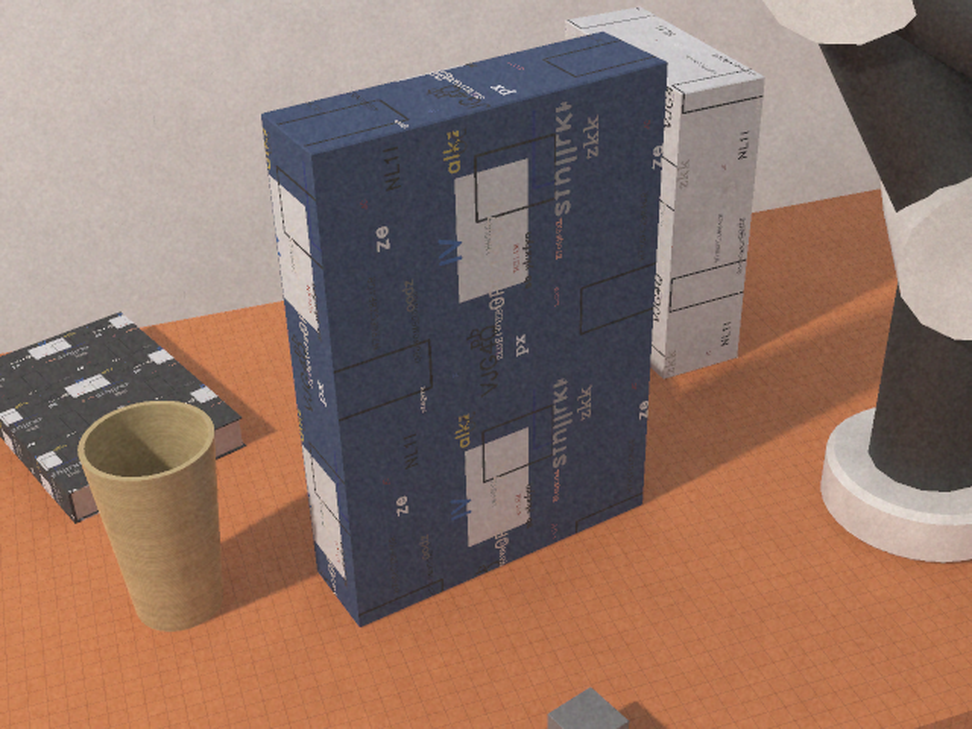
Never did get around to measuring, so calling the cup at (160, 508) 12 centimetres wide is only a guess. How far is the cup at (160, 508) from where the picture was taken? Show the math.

Physical span ≈ 5.9 cm
Opposite edges: (107, 535), (217, 495)
Span in the image = √((217 − 107)² + (535 − 495)²) = 117 px
Focal length ≈ 1310 px
Distance = focal length × physical span ÷ span in the image = 1310 × 5.9 ÷ 117 = 66.1 cm
